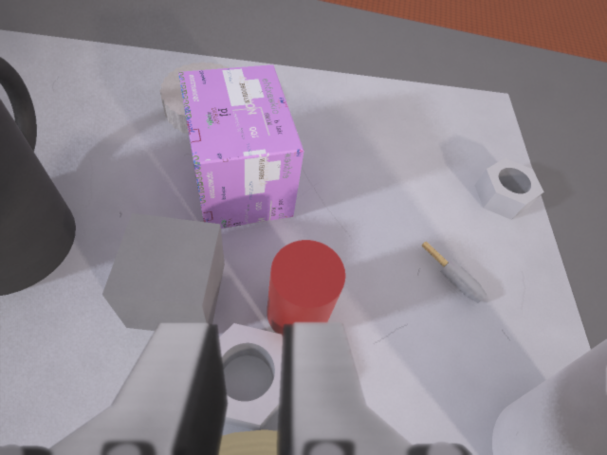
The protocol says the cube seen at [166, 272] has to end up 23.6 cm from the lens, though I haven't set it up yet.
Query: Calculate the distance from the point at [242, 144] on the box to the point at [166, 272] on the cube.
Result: I'd say 6.8 cm.
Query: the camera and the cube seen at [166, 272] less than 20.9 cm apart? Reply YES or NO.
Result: YES
